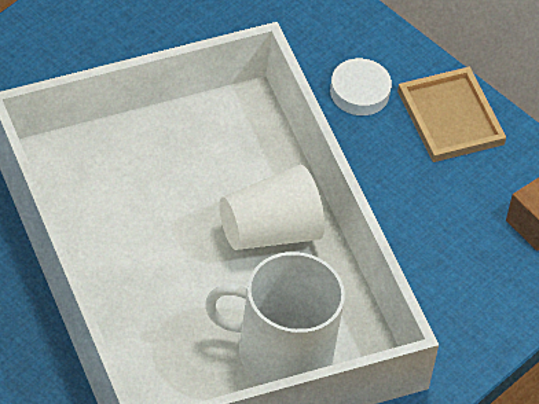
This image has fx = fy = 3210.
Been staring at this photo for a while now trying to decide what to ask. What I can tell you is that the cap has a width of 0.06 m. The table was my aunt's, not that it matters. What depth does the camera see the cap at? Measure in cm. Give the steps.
True size ≈ 6.0 cm (from the question)
Edges: (330, 87), (389, 87)
Apparent size = 389 − 330 = 59 px
Depth = focal length × true size ÷ apparent size = 3210 × 6.0 ÷ 59 = 326.4 cm
